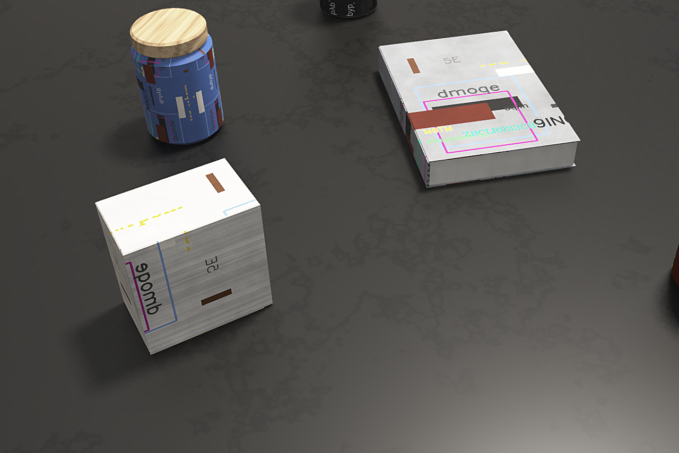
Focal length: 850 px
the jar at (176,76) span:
0.121 meters
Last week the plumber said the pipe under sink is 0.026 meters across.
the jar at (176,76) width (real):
0.07 meters
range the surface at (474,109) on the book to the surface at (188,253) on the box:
0.325 meters
